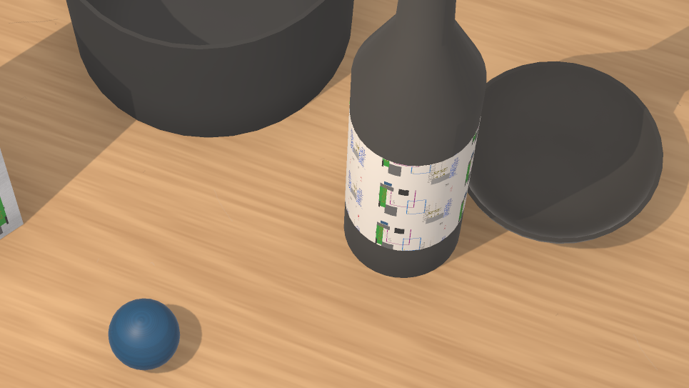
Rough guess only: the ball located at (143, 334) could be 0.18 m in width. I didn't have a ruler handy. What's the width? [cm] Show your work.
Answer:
Distance ≈ 111.5 cm
Edge pixels: (108, 334), (179, 334)
Apparent size = 179 − 108 = 71 px
Focal length ≈ 1790 px
True size = distance × apparent size / focal length = 111.5 × 71 / 1790 = 4.4 cm
